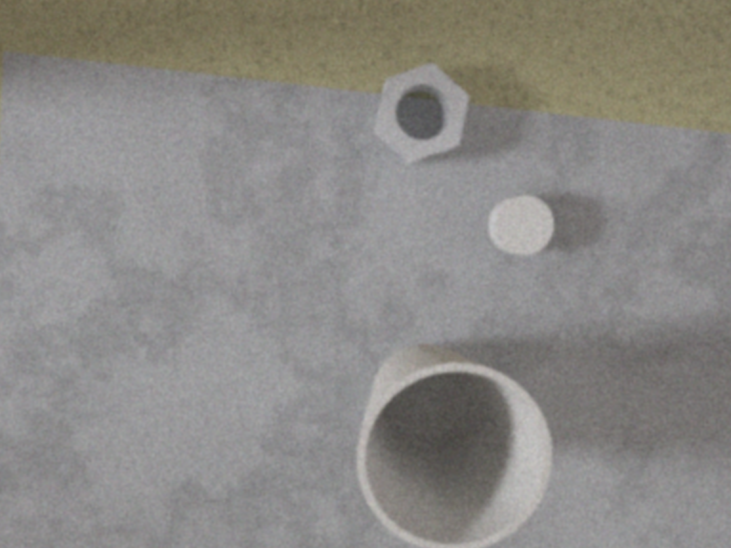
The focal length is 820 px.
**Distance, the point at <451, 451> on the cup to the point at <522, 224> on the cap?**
roughly 112 millimeters

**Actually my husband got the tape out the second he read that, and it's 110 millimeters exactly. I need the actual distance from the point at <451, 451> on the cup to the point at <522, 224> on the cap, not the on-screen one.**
110 millimeters

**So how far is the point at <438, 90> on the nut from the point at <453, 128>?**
roughly 19 millimeters

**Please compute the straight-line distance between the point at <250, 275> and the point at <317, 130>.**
roughly 76 millimeters

